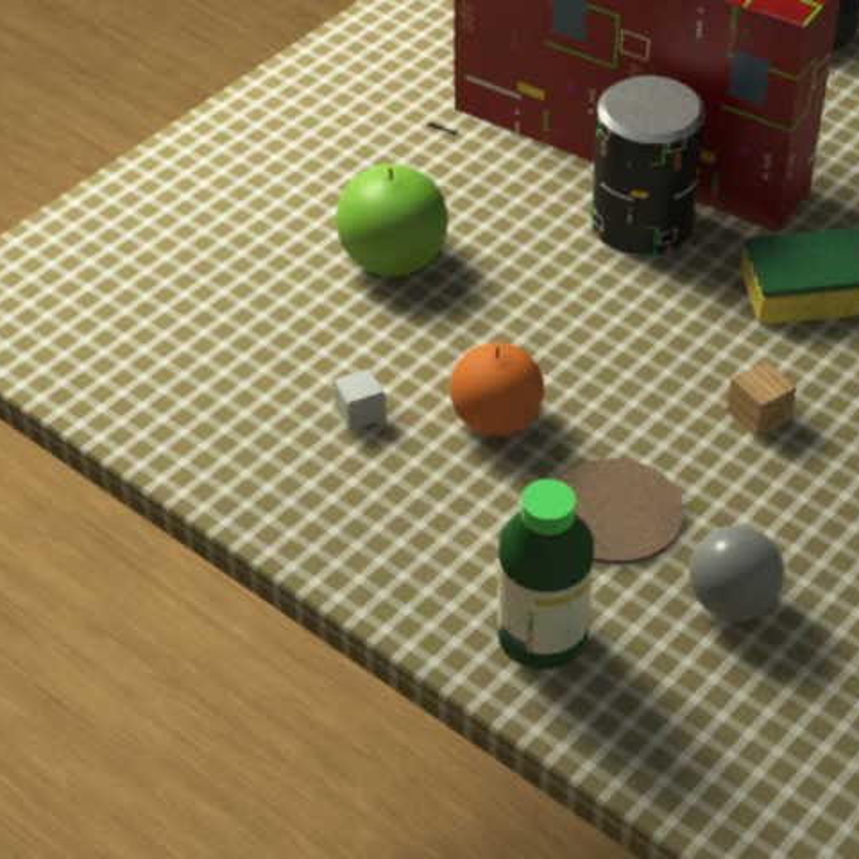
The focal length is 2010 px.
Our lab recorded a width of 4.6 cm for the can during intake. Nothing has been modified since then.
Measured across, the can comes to 4.6 cm.
